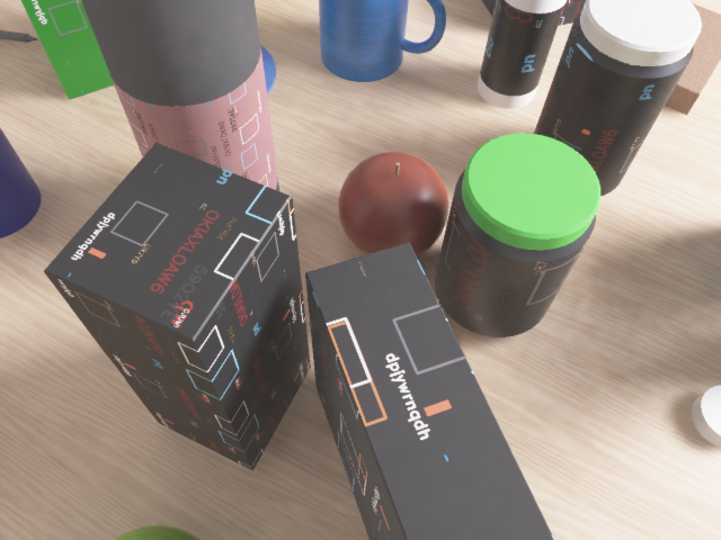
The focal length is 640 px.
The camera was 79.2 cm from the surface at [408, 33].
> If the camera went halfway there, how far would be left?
39.6 cm
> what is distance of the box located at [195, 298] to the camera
31.7 cm
